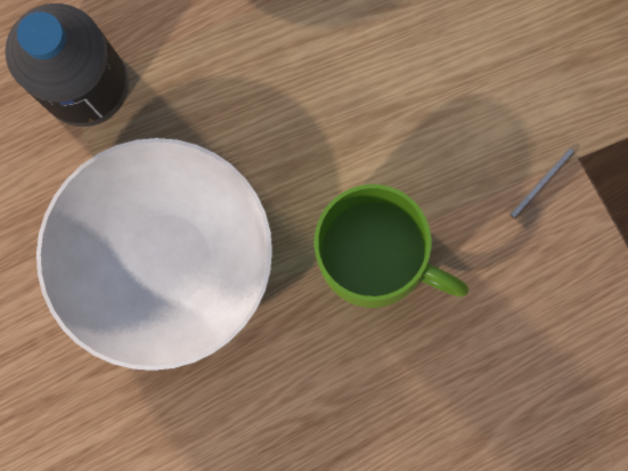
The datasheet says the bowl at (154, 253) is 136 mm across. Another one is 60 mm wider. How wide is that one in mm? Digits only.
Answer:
196
